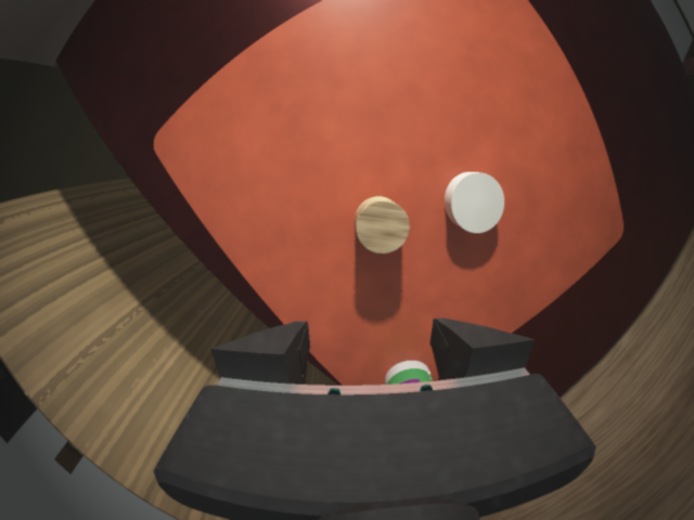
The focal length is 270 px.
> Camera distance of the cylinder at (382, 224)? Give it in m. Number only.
0.227
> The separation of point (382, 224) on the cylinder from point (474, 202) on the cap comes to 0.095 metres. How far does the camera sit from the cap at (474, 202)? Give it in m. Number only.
0.237
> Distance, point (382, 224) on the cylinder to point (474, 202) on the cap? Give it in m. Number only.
0.095
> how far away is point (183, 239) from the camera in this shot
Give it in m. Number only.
0.27
